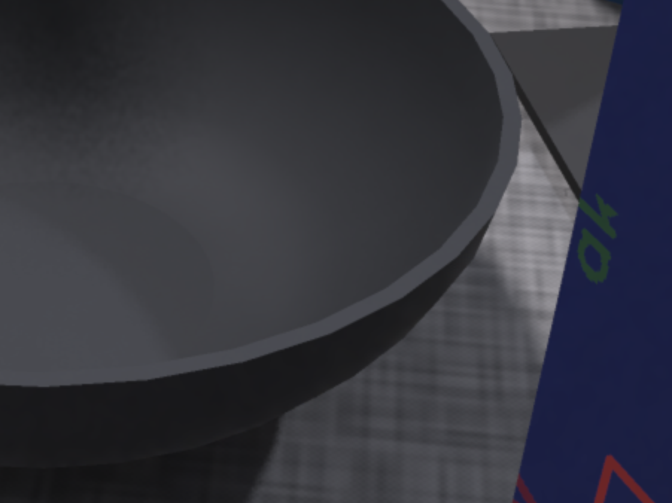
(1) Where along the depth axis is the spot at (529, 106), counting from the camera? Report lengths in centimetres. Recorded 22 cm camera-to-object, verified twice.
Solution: 22 cm
